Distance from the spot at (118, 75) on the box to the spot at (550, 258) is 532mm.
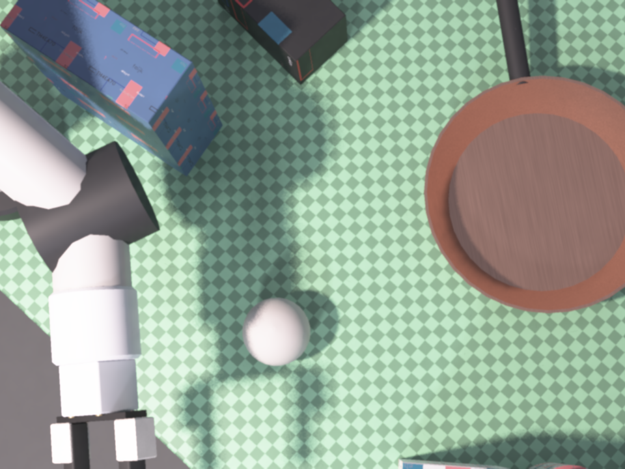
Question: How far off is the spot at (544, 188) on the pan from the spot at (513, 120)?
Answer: About 90mm.

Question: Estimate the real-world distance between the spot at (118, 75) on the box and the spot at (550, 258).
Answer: 532mm.

